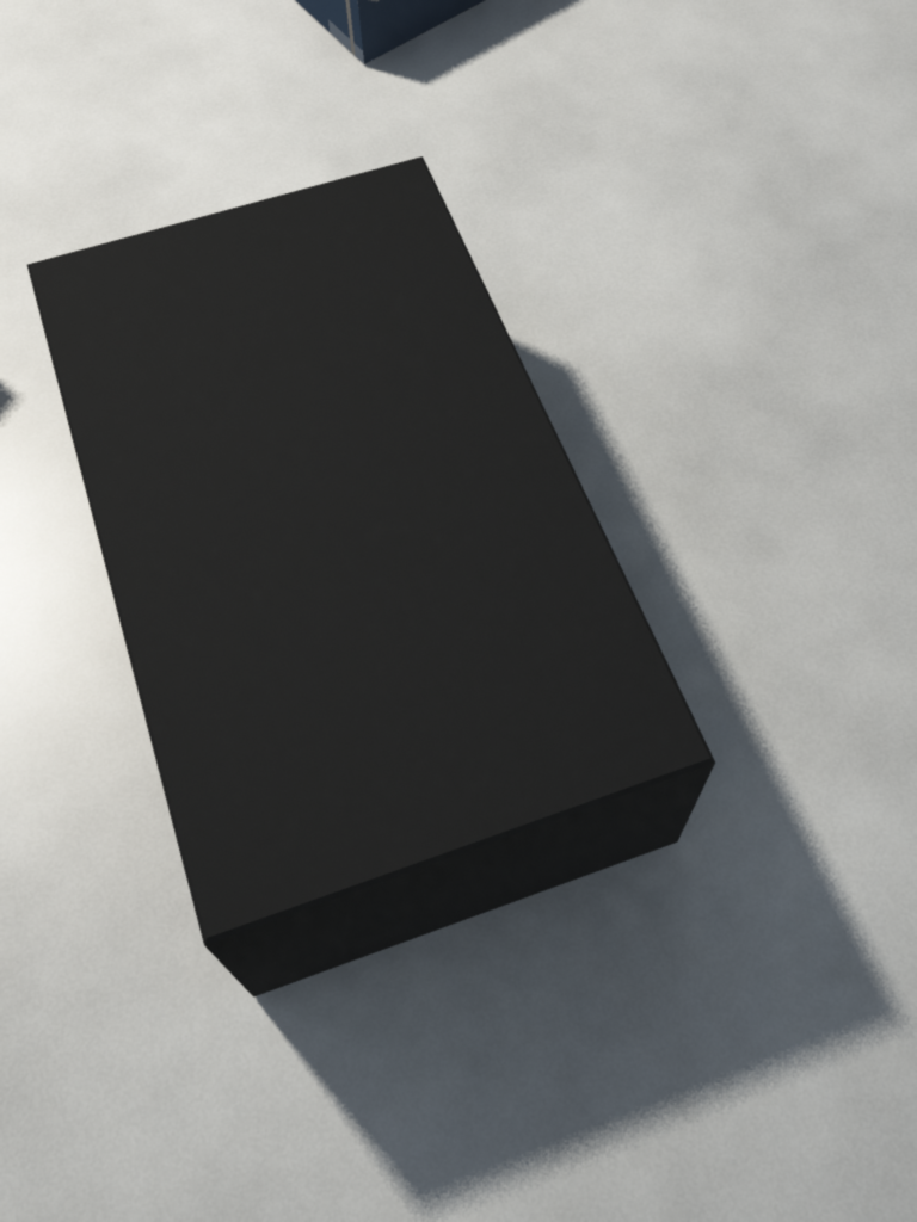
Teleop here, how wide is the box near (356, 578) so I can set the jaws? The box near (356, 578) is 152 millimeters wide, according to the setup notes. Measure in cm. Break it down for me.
True size = 15.2 cm (as stated)
No estimate is needed, so the answer is 15.2 cm.
